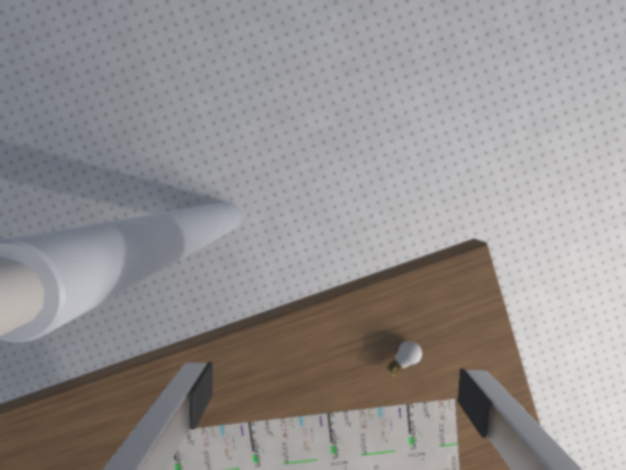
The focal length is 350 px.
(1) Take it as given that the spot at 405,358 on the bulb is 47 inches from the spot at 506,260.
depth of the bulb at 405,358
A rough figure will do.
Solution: 15 inches
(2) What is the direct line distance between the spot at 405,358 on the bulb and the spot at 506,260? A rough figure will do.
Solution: 47 inches
